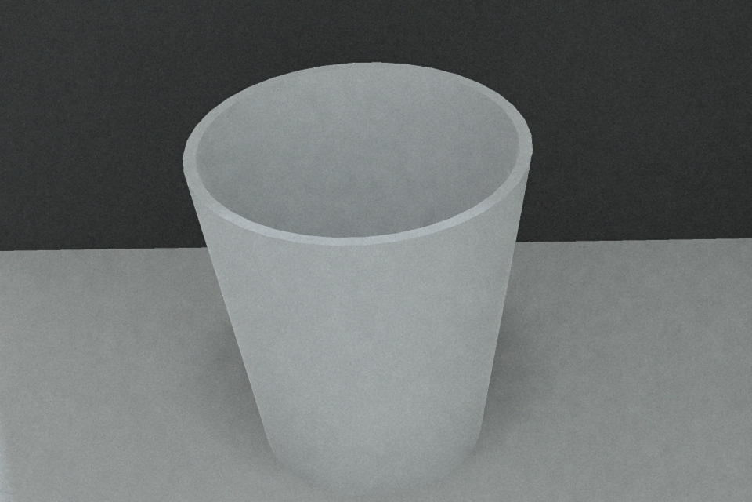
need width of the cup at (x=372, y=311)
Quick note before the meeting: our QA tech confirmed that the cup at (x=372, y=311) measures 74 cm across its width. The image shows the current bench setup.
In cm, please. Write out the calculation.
74 cm can't be right, so I'll go by the picture.
Depth ≈ 36.8 cm
Opposite edges: (207, 247), (504, 302)
Apparent size = √((504 − 207)² + (302 − 247)²) = 302 px
Focal length ≈ 1530 px
Physical size = depth × apparent size ÷ focal length = 36.8 × 302 ÷ 1530 = 7.3 cm
